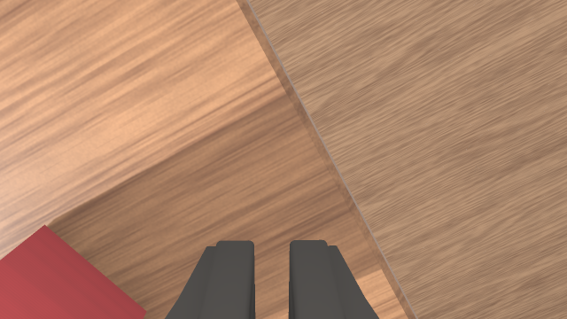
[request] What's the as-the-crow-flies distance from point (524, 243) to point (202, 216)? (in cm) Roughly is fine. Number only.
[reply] 104
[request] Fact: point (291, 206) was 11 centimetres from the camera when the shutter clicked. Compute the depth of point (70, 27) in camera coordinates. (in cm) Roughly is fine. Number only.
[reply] 10
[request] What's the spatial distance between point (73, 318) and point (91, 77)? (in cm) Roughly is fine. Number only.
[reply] 6
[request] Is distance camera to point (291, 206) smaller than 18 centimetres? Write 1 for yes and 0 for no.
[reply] 1
